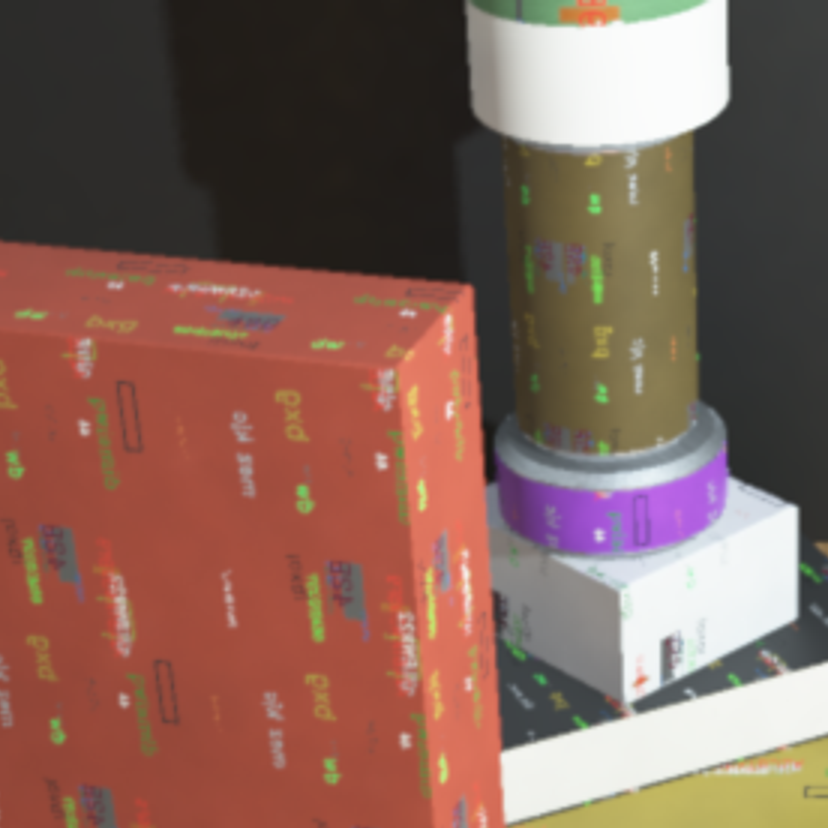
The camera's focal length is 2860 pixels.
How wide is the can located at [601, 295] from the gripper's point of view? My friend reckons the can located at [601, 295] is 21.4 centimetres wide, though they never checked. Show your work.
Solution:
Distance from the camera ~ 100.1 cm
Endpoints: (512, 298), (695, 293)
Size in pixels = sqrt((695 - 512)**2 + (298 - 293)**2) = 183 px
Actual size = distance from the camera * size in pixels / focal length = 100.1 * 183 / 2860 = 6.4 cm
